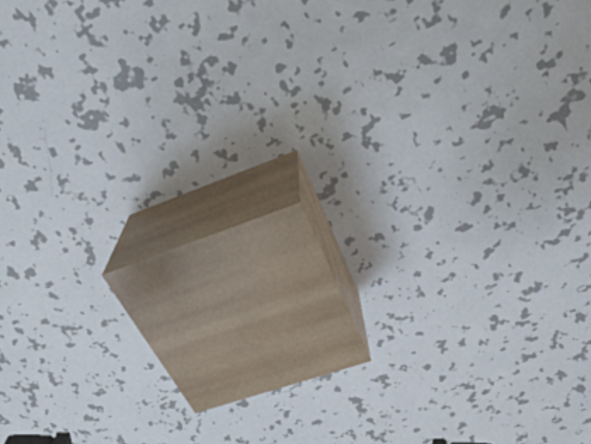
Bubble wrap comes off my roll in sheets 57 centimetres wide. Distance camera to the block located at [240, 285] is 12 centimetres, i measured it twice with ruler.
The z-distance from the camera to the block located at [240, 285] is 12 centimetres.
